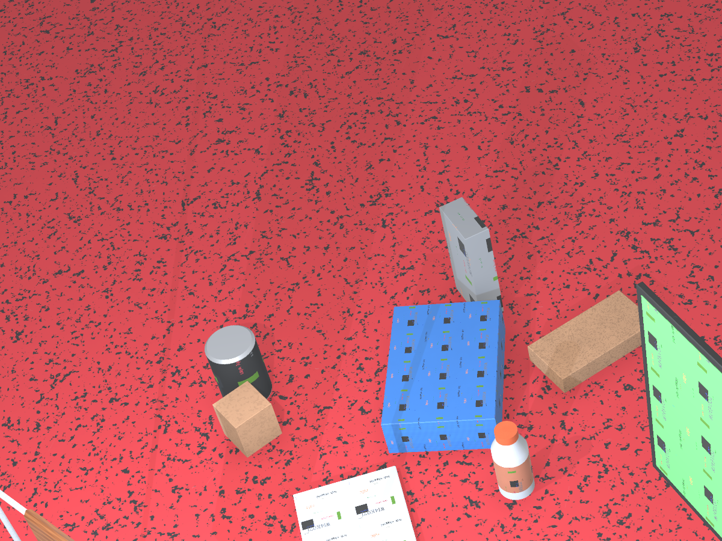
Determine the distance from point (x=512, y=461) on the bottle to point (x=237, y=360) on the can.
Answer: Around 0.43 m
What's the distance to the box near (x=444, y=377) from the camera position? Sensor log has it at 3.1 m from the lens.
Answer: 3.1 m
